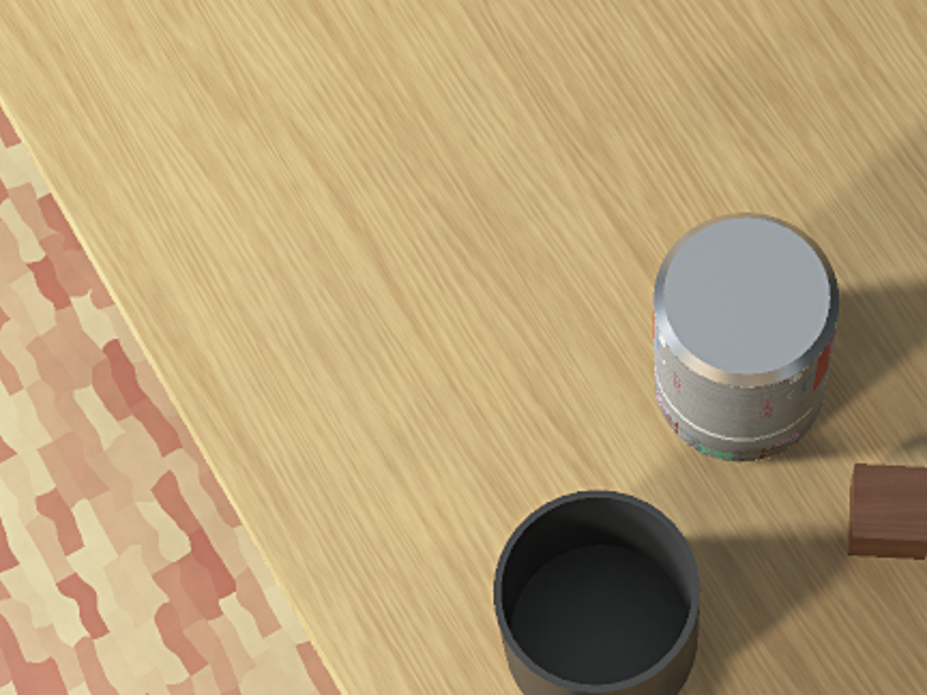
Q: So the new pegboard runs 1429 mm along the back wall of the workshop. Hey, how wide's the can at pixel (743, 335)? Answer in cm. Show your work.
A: Distance ~ 107.6 cm
Endpoints: (655, 337), (833, 337)
Size in the image = 833 - 655 = 178 px
Focal length ~ 2720 px
True size = distance * size in the image / focal length = 107.6 * 178 / 2720 = 7.0 cm
